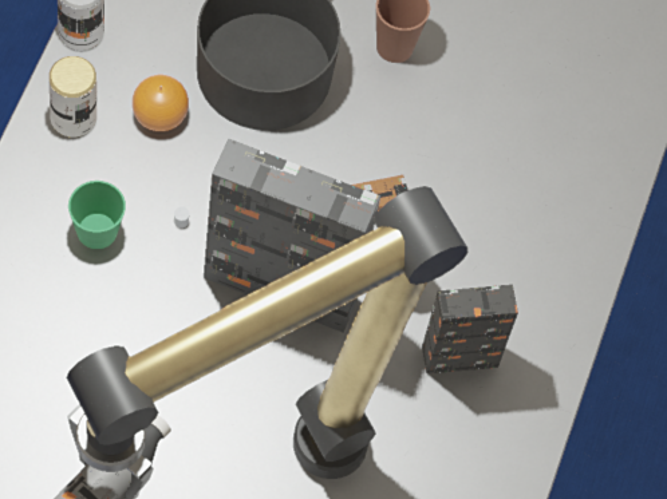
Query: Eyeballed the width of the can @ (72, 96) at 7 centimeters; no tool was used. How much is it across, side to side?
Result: about 6 centimeters
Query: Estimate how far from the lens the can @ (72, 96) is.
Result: about 324 centimeters
